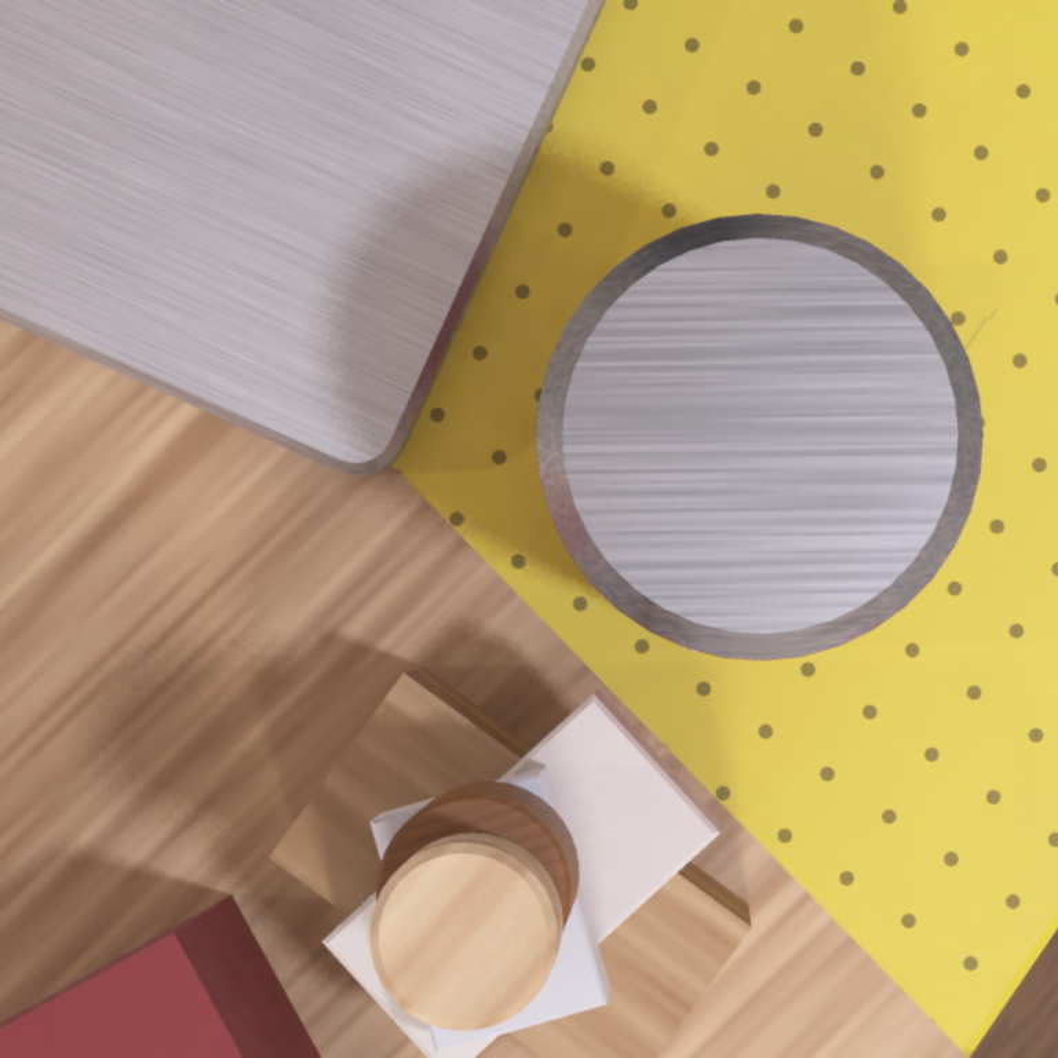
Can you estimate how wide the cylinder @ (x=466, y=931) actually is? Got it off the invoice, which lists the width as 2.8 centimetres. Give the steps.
Actual size: about 2.8 cm (from the question)
No estimate is needed, so the answer is 2.8 cm.
